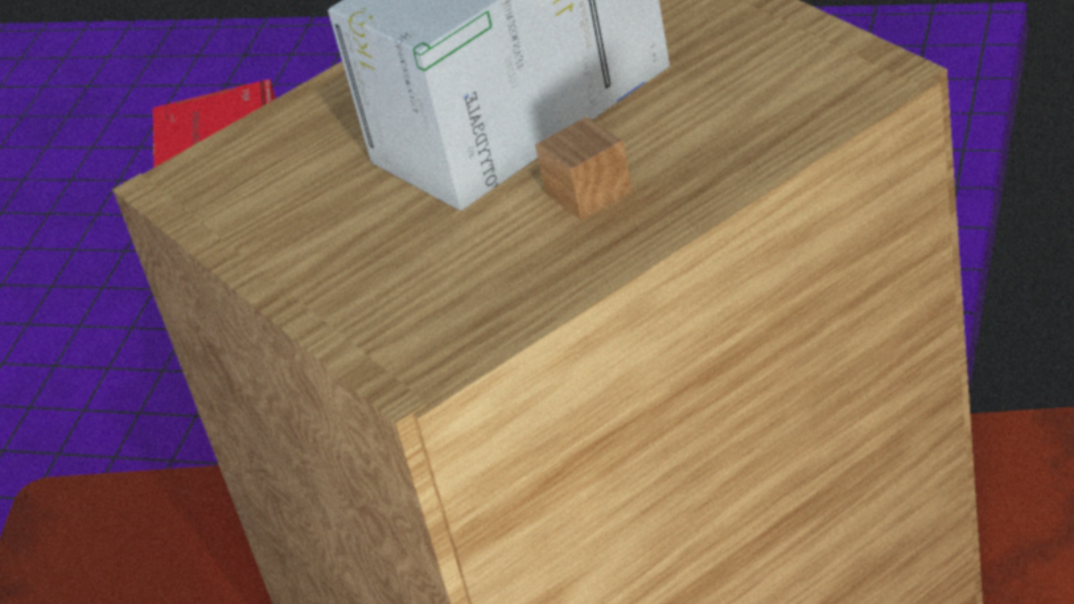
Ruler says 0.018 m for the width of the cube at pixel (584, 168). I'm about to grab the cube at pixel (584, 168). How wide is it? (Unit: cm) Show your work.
Real span: about 1.8 cm, as given
Answer: 1.8 cm
